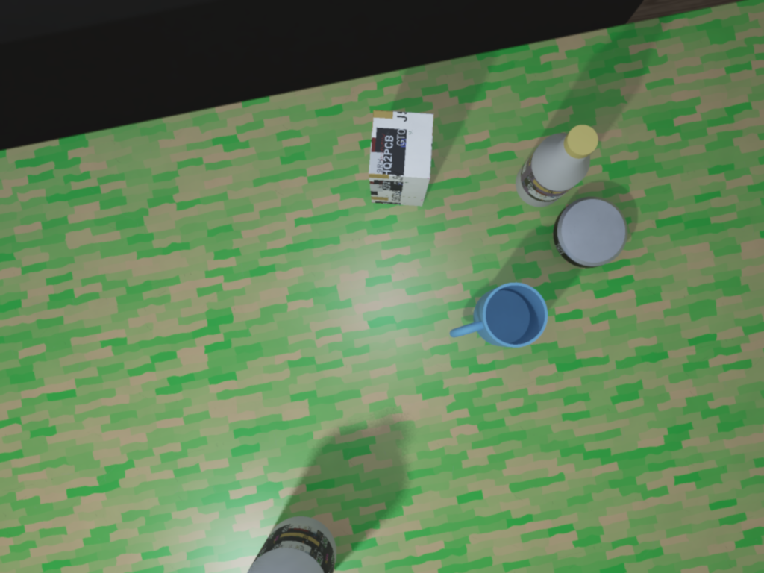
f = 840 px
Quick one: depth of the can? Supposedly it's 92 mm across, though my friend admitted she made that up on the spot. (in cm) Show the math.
Actual size ~ 8.8 cm
Edges: (564, 258), (616, 207)
Size in the image = sqrt((616 - 564)**2 + (258 - 207)**2) = 73 px
Distance = focal length * actual size / size in the image = 840 * 8.8 / 73 = 101.3 cm
